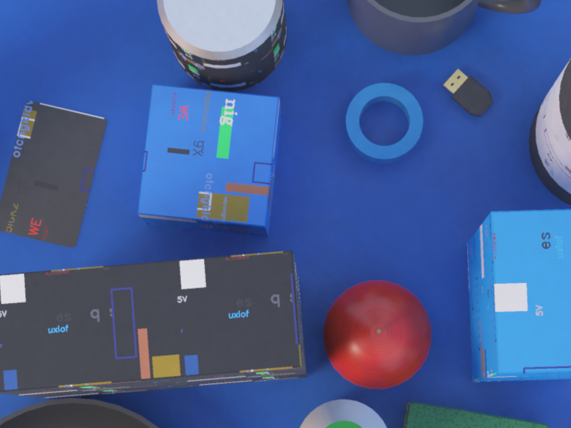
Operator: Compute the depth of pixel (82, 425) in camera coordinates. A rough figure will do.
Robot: That's 113 centimeters.
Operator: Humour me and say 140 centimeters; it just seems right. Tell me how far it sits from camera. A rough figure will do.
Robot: Pixel (82, 425) sits about 113 centimeters away.
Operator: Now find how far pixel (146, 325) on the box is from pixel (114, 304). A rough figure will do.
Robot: That's roughly 2 centimeters.
